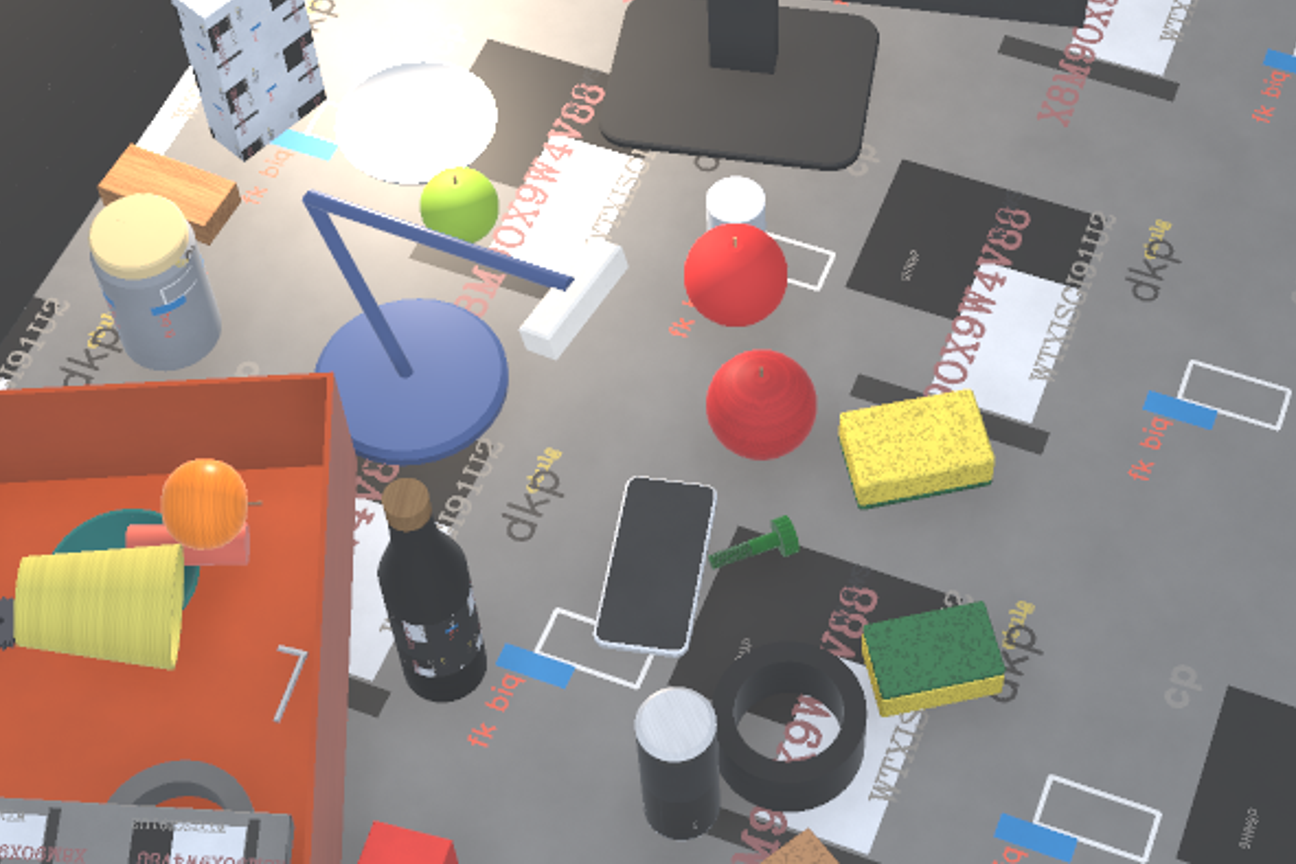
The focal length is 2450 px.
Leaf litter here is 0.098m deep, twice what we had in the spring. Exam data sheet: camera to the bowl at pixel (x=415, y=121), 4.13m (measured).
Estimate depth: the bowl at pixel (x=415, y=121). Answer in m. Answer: 4.13m
